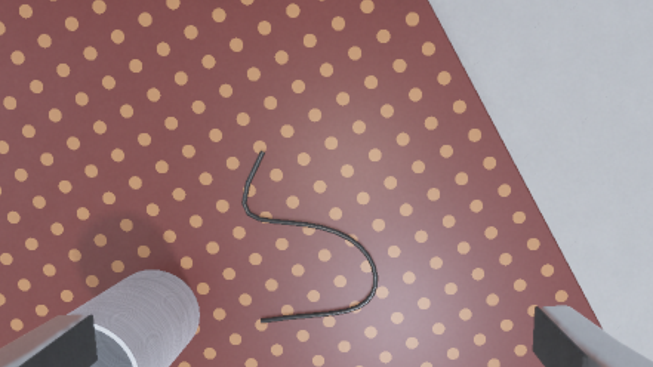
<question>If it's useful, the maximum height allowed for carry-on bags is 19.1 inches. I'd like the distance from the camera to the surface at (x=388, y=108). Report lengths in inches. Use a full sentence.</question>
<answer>The z-distance from the camera to the surface at (x=388, y=108) is 14.5 inches.</answer>
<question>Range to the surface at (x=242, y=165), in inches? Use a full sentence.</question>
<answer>The surface at (x=242, y=165) sits 15.2 inches from the camera.</answer>
